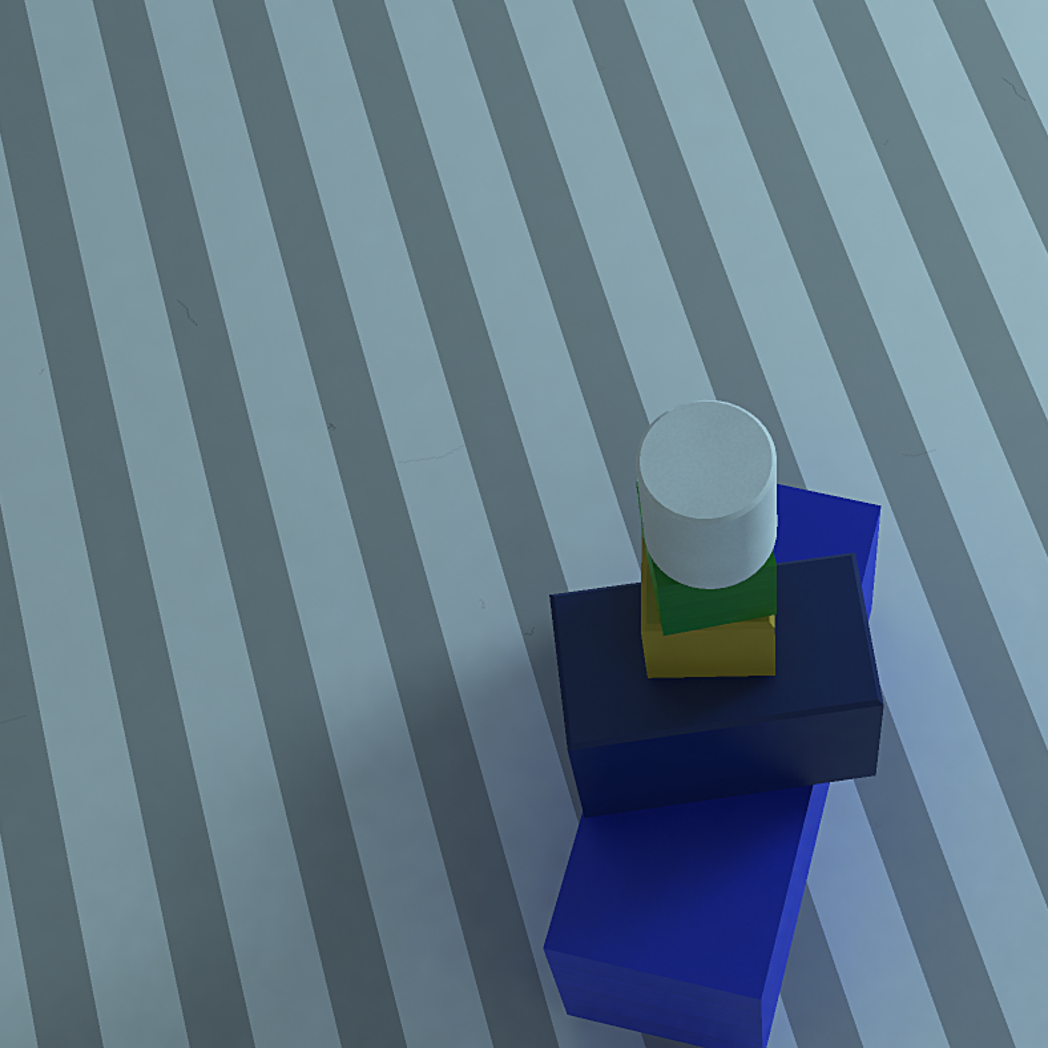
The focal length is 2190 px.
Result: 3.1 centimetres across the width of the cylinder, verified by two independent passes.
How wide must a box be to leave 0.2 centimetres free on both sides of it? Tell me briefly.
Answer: It works out to 3.5 centimetres.
